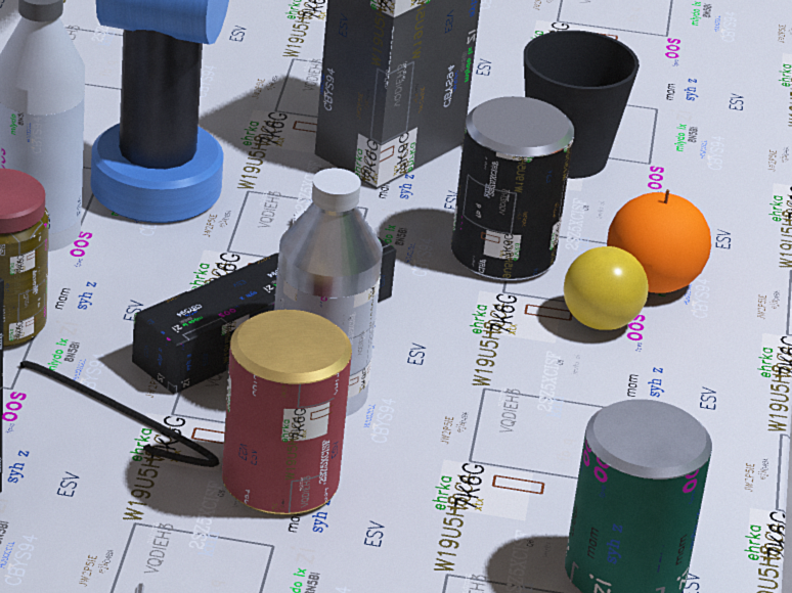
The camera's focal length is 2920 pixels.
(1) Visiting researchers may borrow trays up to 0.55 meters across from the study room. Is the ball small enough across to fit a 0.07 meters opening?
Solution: yes
